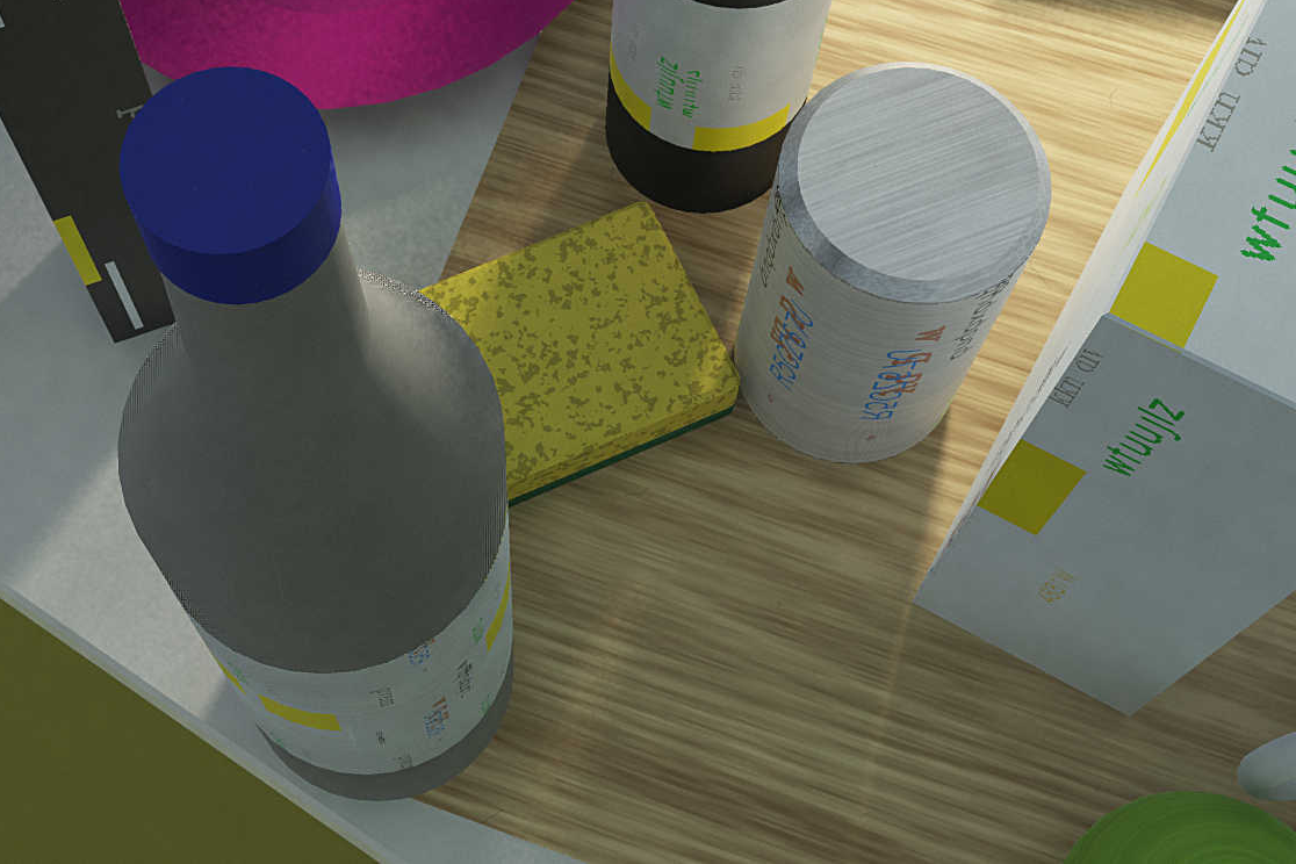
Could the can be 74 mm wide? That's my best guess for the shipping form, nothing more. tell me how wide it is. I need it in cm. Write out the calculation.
Distance from the camera ~ 48.6 cm
Edge pixels: (769, 201), (993, 322)
Size in pixels = sqrt((993 - 769)**2 + (322 - 201)**2) = 255 px
Focal length ~ 1970 px
Real size = distance from the camera * size in pixels / focal length = 48.6 * 255 / 1970 = 6.3 cm
